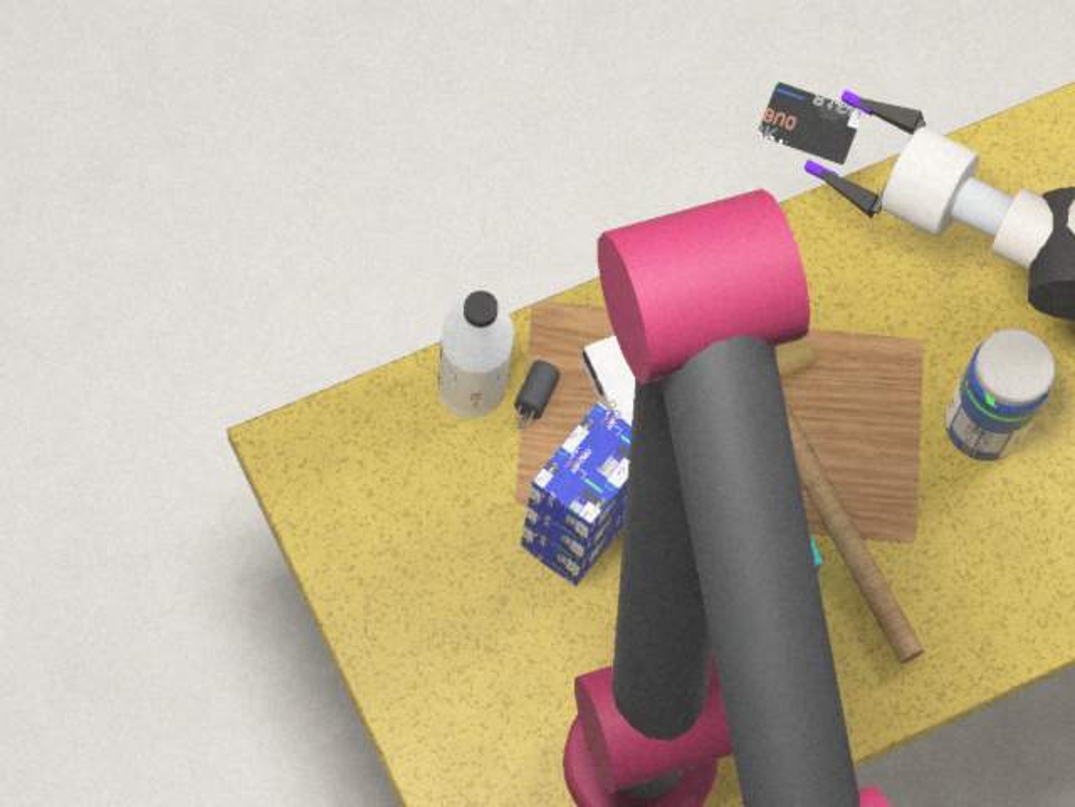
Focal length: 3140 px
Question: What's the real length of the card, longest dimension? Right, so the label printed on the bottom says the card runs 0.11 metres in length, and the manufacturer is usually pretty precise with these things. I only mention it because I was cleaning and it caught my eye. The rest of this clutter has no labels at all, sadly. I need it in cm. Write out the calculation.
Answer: Physical size = 11.0 cm (given)
No estimate is needed, so the answer is 11.0 cm.
